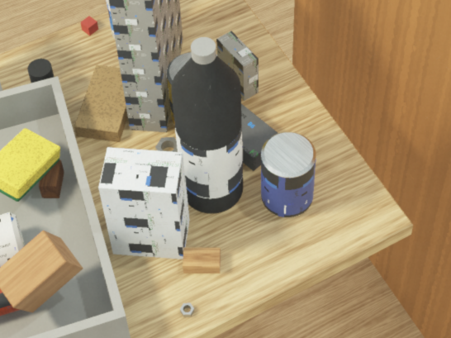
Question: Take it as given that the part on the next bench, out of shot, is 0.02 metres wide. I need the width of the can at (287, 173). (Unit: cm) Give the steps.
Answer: Distance from the camera ≈ 137.8 cm
Edge pixels: (261, 174), (314, 174)
Span in pixels = 314 - 261 = 53 px
Focal length ≈ 1030 px
Physical span = distance from the camera · span in pixels / focal length = 137.8 · 53 / 1030 = 7.1 cm
